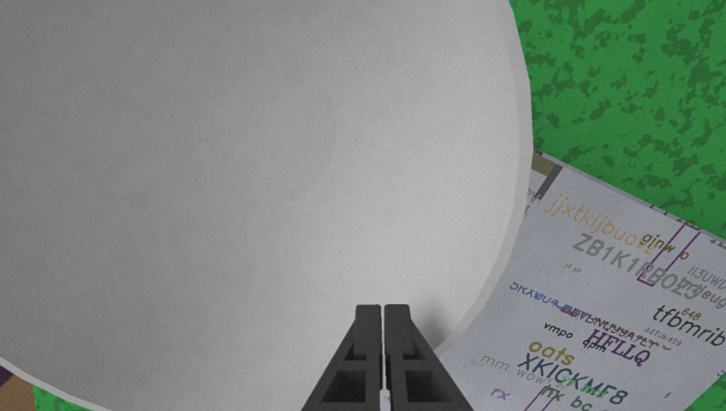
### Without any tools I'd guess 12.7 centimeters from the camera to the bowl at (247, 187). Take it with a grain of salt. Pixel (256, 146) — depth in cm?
16.1

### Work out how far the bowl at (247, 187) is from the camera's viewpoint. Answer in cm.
16.8

